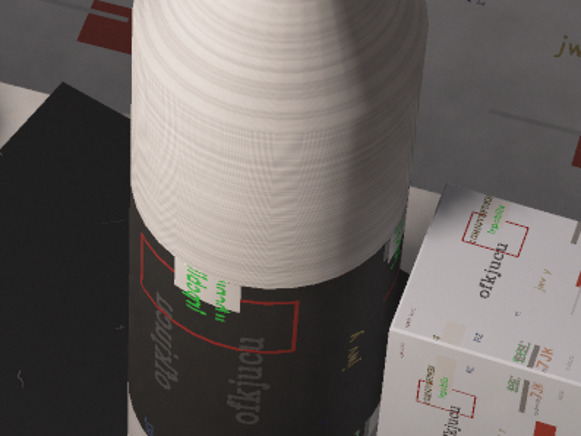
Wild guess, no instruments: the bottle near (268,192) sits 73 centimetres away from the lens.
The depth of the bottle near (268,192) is 100.4 centimetres.
